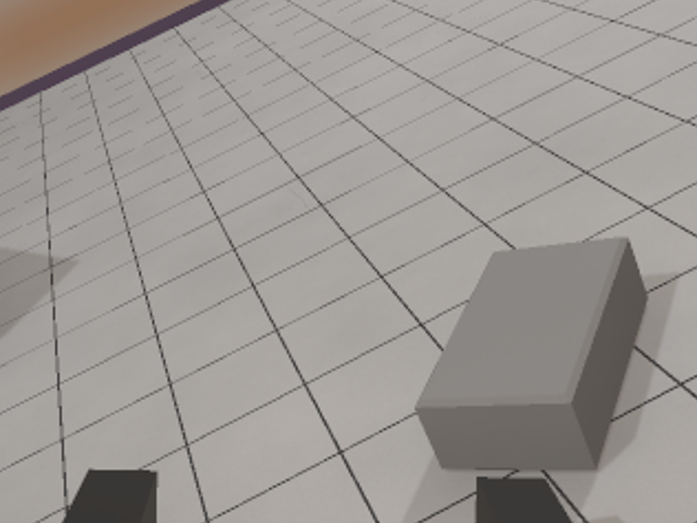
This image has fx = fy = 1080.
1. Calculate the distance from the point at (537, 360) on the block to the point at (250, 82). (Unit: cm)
approx. 32.9 centimetres
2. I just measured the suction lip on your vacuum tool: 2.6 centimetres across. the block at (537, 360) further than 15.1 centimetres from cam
yes
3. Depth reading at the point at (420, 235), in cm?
approx. 30.4 centimetres
